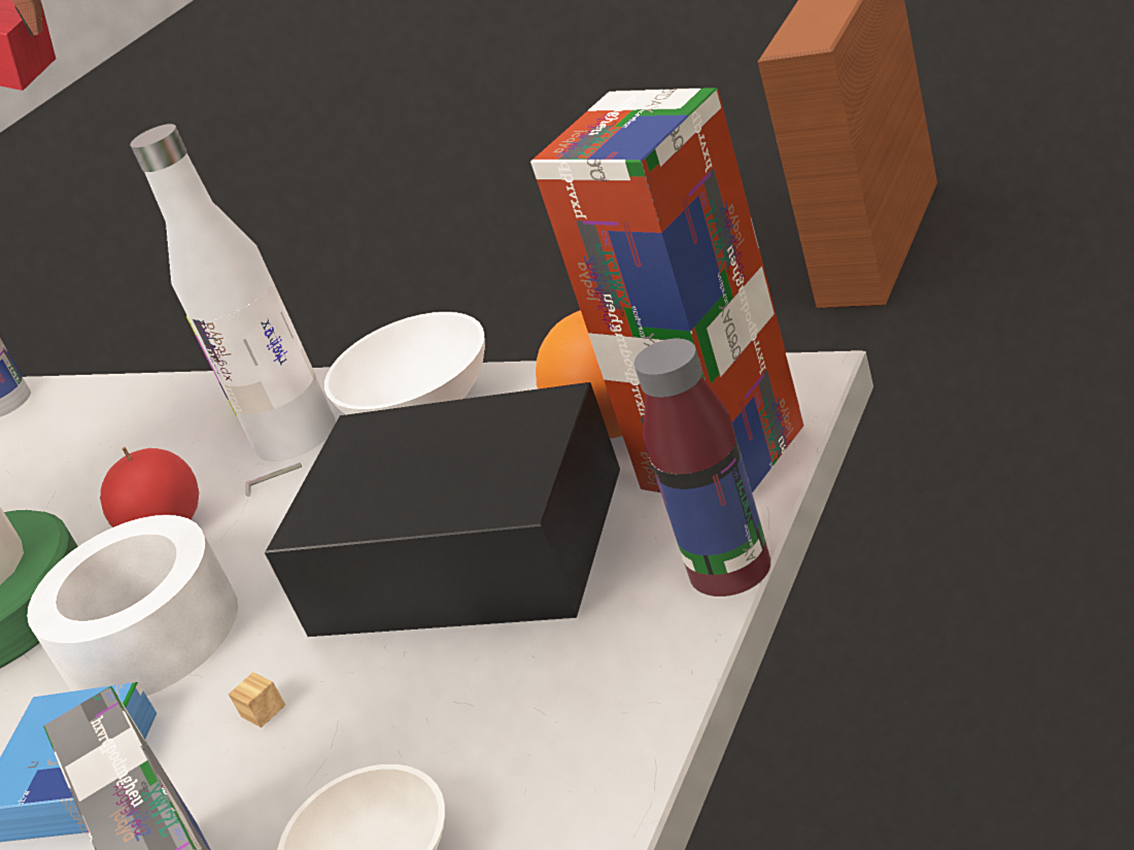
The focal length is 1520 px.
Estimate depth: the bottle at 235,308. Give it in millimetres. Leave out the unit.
967
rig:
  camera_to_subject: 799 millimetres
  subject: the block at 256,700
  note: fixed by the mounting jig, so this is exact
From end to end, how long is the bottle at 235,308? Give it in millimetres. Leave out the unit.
235
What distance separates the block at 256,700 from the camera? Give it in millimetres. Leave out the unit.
799
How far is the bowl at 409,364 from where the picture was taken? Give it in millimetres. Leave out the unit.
1057
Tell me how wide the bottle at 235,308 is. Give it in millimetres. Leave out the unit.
58
